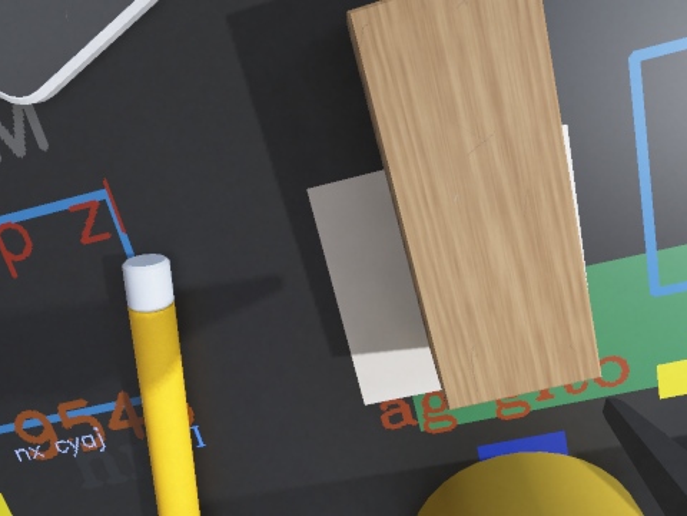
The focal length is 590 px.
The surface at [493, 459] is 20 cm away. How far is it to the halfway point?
10 cm

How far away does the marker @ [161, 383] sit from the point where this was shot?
17.7 cm

